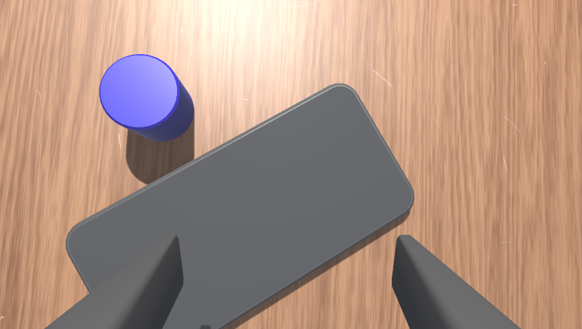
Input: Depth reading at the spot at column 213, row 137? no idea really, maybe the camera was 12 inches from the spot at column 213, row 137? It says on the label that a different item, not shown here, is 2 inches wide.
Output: Depth: 6 inches.
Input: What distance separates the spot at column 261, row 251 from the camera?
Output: 6 inches or so.
